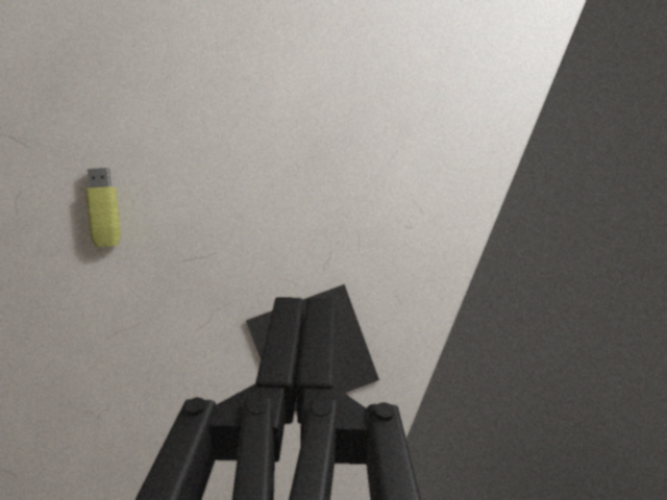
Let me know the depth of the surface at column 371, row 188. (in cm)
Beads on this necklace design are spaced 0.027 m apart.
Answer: 28.5 cm
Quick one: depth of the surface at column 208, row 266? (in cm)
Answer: 28.3 cm
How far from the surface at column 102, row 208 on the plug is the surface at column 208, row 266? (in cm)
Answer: 7.2 cm
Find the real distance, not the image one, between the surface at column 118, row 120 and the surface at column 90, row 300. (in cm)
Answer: 11.5 cm
